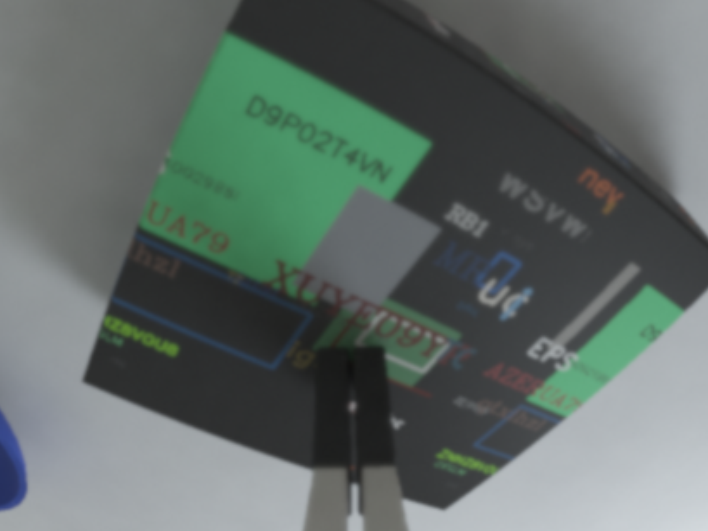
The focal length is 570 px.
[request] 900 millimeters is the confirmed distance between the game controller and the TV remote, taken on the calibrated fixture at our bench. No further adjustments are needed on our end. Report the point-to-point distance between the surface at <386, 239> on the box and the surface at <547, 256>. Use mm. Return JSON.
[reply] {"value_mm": 29}
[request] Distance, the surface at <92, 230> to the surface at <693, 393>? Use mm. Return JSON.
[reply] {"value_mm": 187}
